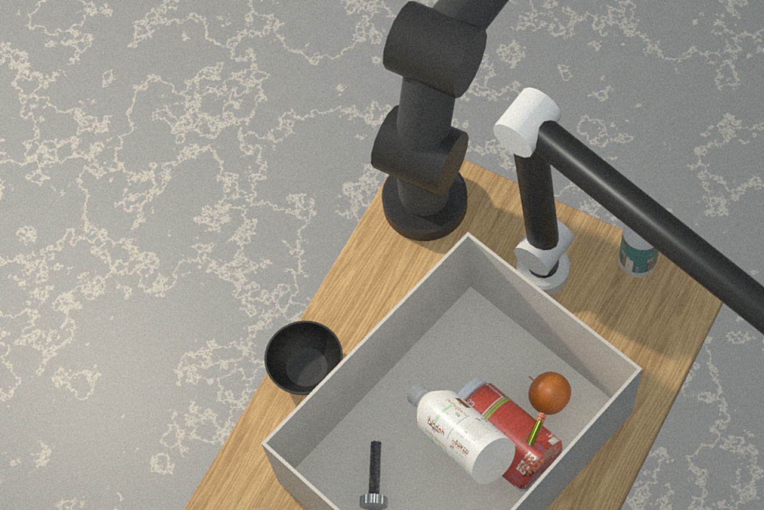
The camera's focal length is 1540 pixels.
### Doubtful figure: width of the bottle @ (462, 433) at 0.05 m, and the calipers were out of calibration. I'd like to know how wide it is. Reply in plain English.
Edge to edge, the bottle @ (462, 433) spans 0.07 m.

